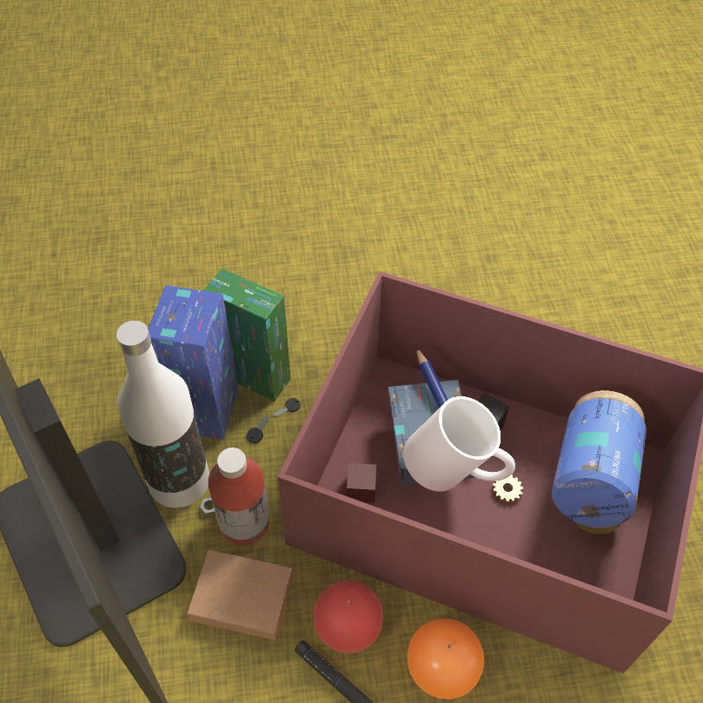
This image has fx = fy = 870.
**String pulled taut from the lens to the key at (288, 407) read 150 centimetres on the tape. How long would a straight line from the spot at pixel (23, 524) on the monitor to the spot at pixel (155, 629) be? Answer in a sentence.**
A string stretched from the spot at pixel (23, 524) on the monitor to the spot at pixel (155, 629) would measure 27.6 centimetres.

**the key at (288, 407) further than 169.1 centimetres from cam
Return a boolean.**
false

